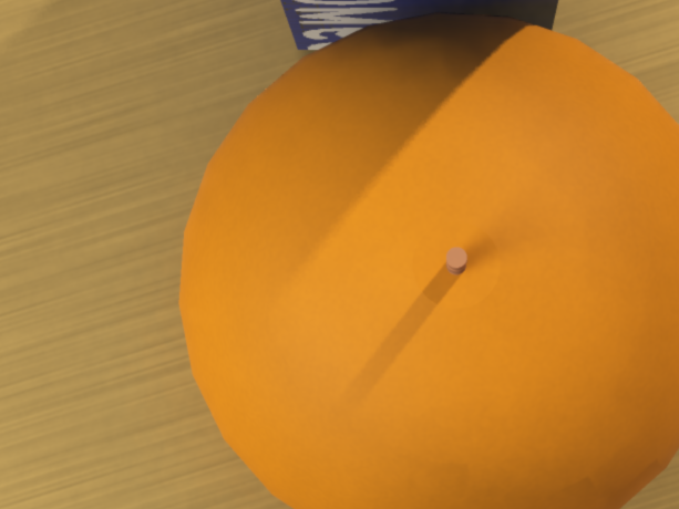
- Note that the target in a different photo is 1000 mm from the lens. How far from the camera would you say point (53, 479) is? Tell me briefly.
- It's 374 mm away.
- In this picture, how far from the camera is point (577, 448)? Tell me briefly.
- It's roughly 311 mm from the lens.
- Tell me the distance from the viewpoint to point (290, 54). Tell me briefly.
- Looks like 379 mm.
